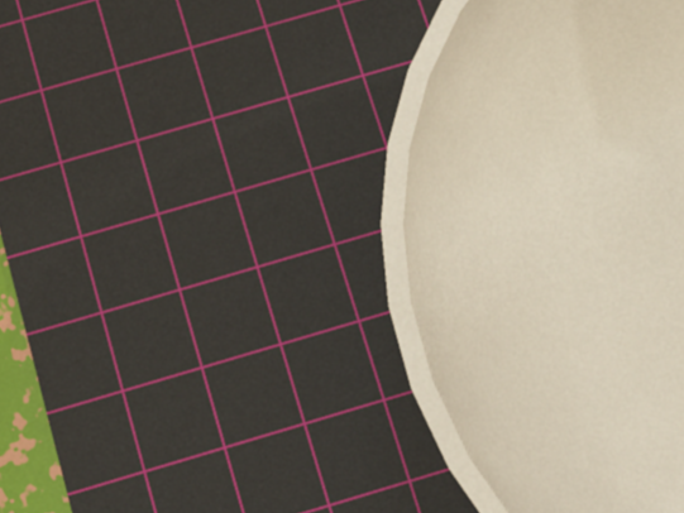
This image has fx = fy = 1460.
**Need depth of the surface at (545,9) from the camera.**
9 in.

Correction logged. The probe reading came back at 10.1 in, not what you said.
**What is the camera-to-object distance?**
10.1 in.

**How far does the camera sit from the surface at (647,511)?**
9.9 in.

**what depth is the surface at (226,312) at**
10.4 in.

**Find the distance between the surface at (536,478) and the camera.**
9.6 in.

